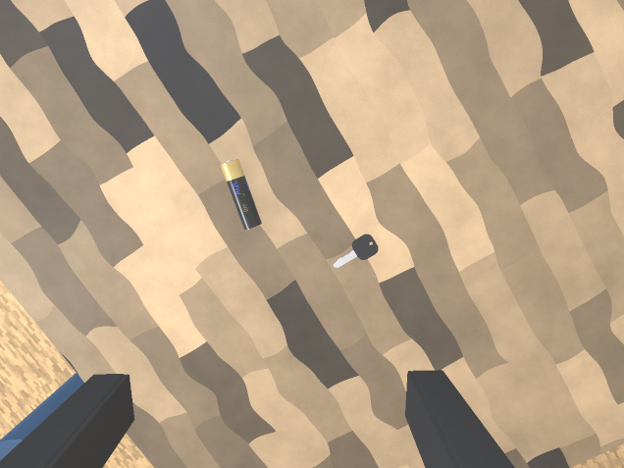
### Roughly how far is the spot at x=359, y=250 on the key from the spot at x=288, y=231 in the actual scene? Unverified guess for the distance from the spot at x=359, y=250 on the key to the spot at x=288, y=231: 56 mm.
73 mm

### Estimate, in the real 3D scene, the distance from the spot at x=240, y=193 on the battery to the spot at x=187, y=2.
174 mm

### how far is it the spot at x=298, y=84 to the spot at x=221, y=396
339 mm

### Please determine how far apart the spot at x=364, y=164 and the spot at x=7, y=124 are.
343 mm

